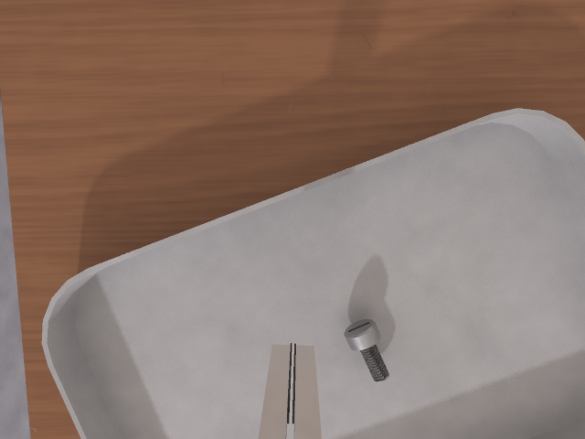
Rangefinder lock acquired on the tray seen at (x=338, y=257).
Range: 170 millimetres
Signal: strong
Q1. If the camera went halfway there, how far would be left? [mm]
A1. 85 millimetres.

